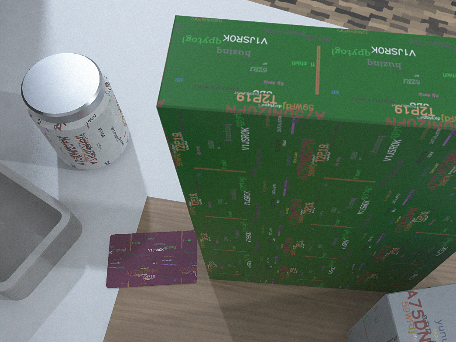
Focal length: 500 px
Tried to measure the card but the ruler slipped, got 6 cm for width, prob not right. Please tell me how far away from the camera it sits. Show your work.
Actual span ≈ 5.3 cm
Edge pixels: (149, 232), (152, 285)
Span in the image = √((152 - 149)² + (285 - 232)²) = 53 px
Distance = focal length × actual span / span in the image = 500 × 5.3 / 53 = 50.0 cm
